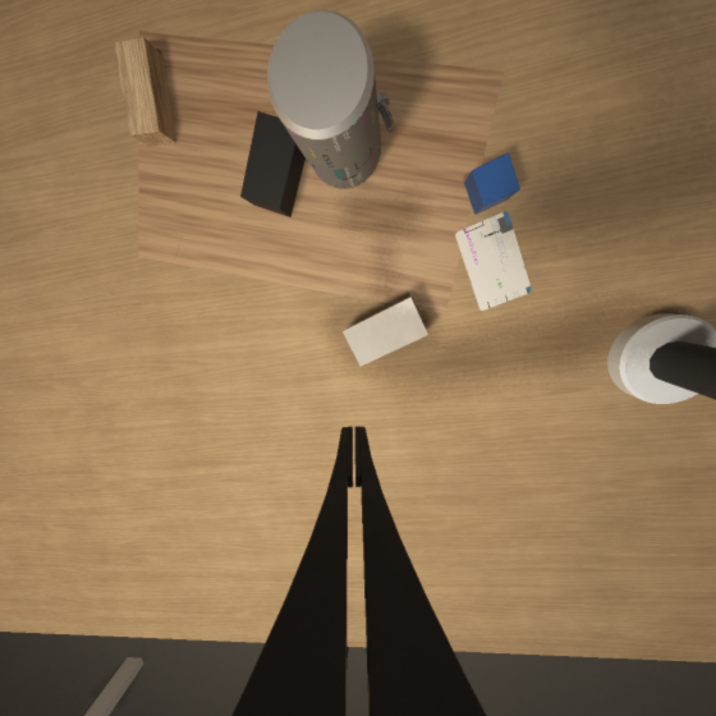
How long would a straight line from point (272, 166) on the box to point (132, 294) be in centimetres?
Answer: I'd say 23.8 centimeters.
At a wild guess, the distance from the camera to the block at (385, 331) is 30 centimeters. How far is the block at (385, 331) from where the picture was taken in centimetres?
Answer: The depth is 30.4 centimeters.
